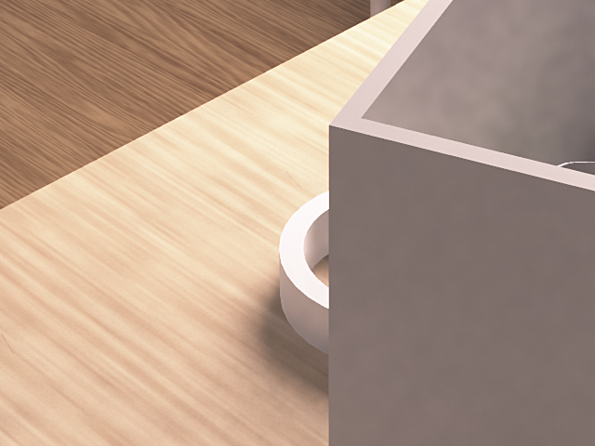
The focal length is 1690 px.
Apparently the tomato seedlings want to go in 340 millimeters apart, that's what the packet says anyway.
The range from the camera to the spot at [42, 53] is 2591 millimeters.
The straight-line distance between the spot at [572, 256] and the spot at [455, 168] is 35 millimeters.
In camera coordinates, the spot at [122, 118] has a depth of 2445 millimeters.
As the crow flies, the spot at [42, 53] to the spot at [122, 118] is 228 millimeters.
